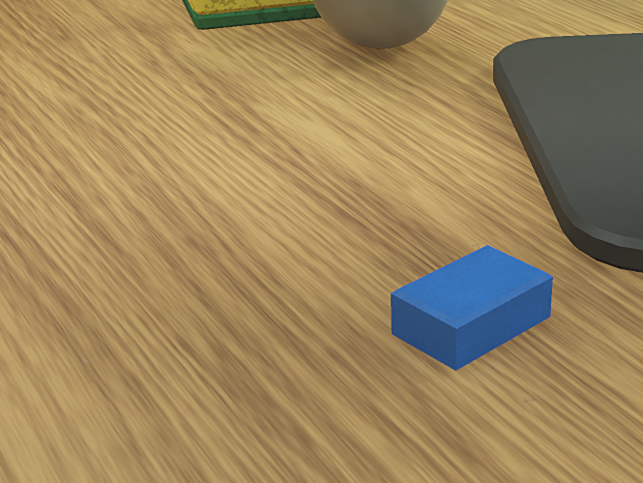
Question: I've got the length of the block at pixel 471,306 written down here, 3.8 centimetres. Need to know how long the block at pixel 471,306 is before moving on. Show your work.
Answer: Physical span ≈ 3.8 cm (your figure)
There's nothing to calculate: the length is 3.8 cm.
